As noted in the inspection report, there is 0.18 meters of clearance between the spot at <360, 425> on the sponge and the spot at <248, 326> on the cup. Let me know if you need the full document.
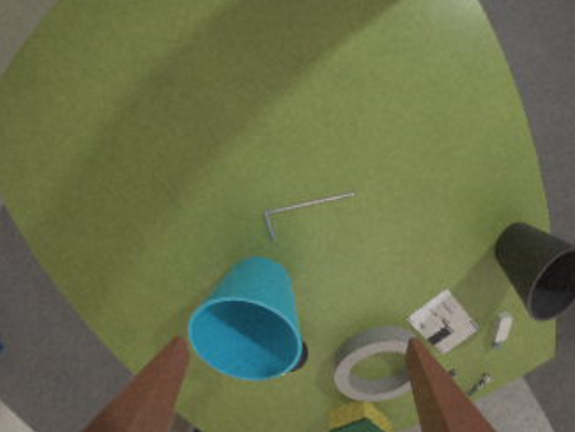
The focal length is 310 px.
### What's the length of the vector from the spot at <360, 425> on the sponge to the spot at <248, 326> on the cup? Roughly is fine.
0.18 meters

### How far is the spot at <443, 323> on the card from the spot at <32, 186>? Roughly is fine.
0.44 meters

